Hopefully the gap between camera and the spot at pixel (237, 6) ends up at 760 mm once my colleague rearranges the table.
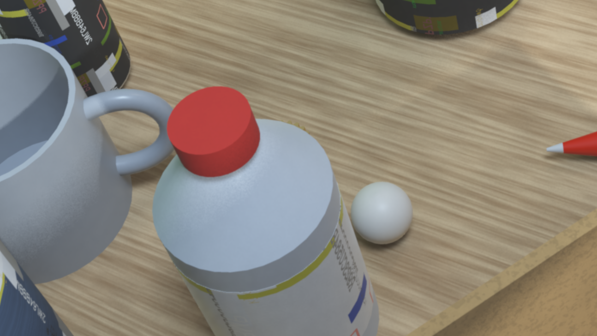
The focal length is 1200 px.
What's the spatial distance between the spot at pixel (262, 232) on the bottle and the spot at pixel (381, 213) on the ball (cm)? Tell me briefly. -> Roughly 10.7 centimeters.
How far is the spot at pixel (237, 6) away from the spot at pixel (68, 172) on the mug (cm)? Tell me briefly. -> Somewhere around 16.5 centimeters.
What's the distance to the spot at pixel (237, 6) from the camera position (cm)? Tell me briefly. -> I'd estimate 64.9 centimeters.
